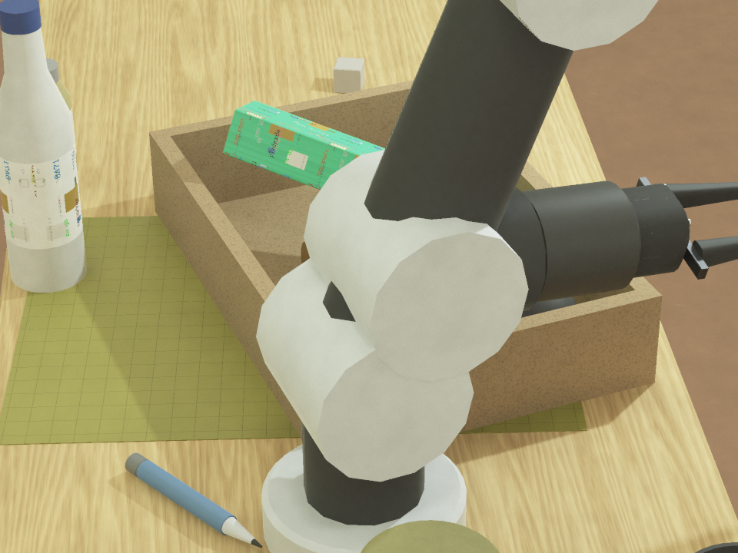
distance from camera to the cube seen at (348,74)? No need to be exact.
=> The z-distance from the camera to the cube seen at (348,74) is 180 cm.
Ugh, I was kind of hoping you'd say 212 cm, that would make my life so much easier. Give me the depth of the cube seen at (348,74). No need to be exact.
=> The camera depth at the cube seen at (348,74) is 180 cm.
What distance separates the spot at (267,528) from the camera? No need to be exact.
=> The spot at (267,528) has a depth from the camera of 125 cm.
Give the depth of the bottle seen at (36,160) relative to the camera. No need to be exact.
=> In camera coordinates, the bottle seen at (36,160) has a depth of 146 cm.
